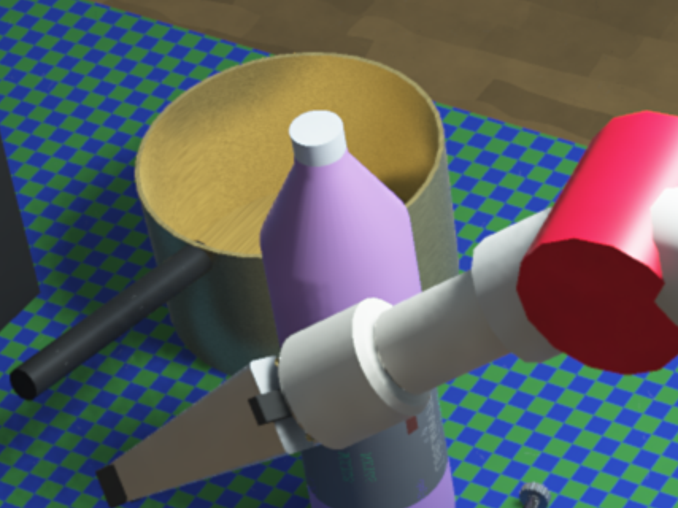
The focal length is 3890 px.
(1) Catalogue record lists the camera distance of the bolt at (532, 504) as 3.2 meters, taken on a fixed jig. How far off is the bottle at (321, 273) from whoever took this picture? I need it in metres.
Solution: 2.99
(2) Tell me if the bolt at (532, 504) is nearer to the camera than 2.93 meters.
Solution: no
